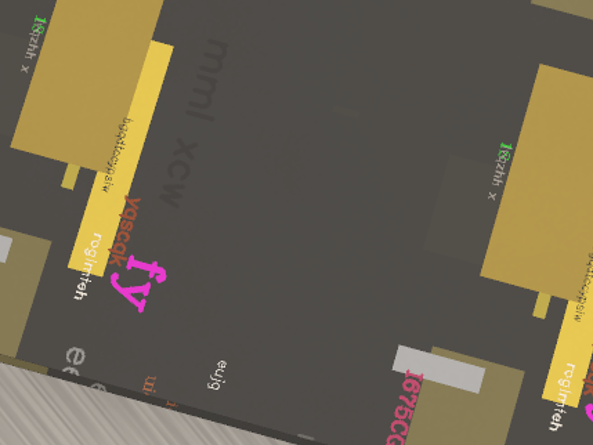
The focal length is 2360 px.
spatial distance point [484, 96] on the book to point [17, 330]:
7.3 cm
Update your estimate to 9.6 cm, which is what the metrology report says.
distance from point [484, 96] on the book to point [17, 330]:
9.6 cm
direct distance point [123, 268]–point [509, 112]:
7.7 cm
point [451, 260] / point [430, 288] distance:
0.6 cm
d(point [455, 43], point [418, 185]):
2.8 cm
